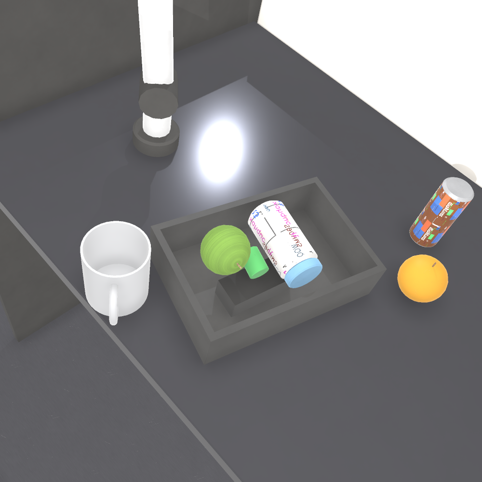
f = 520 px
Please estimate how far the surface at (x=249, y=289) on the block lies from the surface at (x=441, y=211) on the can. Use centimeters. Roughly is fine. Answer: 35 cm.
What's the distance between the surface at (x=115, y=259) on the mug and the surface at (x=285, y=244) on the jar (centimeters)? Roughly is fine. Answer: 26 cm.
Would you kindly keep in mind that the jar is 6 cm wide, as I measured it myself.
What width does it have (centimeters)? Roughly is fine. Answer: 6 cm.
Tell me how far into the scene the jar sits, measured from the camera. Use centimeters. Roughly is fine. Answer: 75 cm.
